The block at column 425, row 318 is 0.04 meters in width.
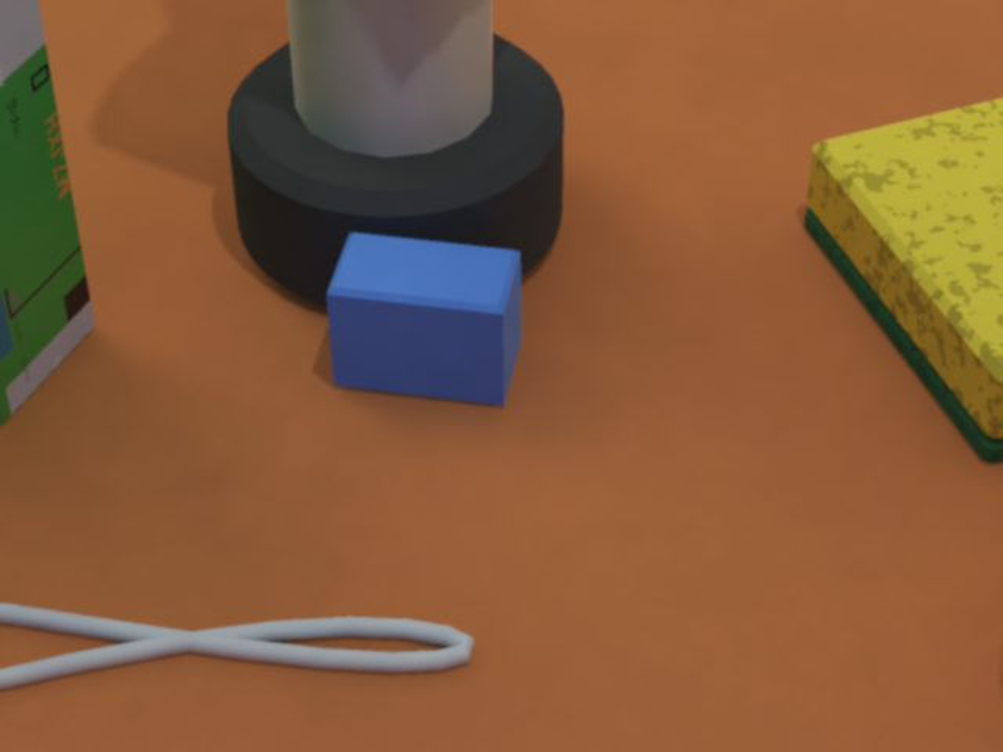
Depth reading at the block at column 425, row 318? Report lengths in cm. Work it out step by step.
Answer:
Physical span = 4.0 cm (as stated)
Edge pixels: (328, 307), (520, 329)
Span in the image = √((520 − 328)² + (329 − 307)²) = 193 px
Focal length ≈ 2210 px
Distance from the camera = focal length × physical span ÷ span in the image = 2210 × 4.0 ÷ 193 = 45.8 cm
